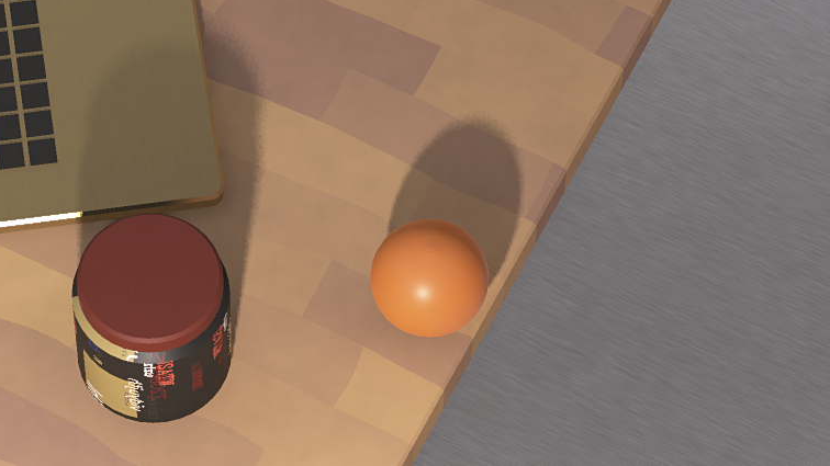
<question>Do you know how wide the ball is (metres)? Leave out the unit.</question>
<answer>0.07</answer>
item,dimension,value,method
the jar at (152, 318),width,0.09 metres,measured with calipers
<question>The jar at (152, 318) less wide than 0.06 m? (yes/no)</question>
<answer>No</answer>
